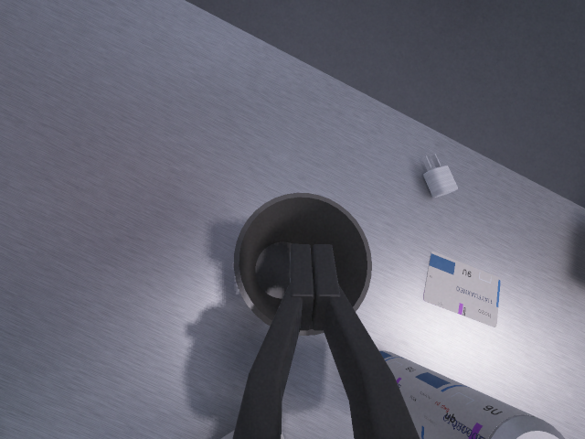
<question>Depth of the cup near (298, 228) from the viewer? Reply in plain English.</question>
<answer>It's roughly 21 centimetres from the lens.</answer>
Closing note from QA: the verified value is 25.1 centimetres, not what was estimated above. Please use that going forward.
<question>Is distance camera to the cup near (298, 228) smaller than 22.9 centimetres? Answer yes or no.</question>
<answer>no</answer>
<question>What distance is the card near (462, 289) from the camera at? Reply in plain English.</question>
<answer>32.3 centimetres from the camera.</answer>
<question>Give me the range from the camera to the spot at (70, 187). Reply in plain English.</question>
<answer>It's 27.4 centimetres away.</answer>
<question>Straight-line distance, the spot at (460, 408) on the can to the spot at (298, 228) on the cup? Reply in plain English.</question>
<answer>Straight line: 17.3 centimetres.</answer>
